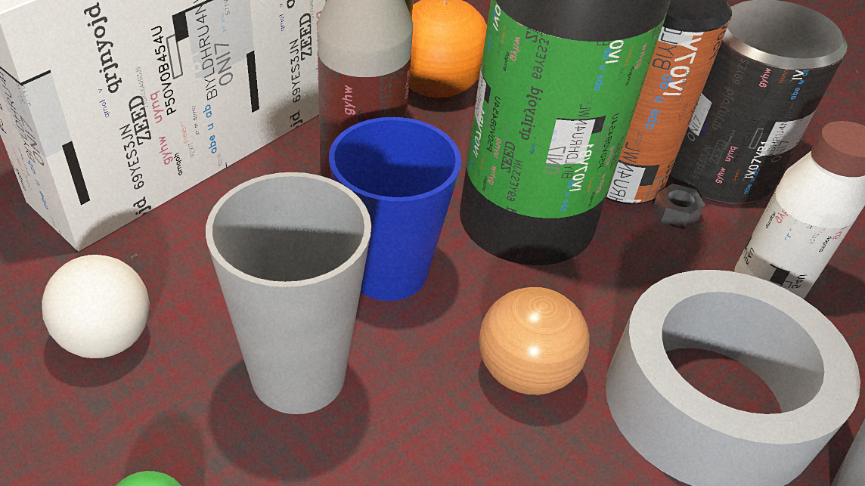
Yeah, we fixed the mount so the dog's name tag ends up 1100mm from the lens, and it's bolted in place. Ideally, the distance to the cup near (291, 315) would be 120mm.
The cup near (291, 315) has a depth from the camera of 358mm.
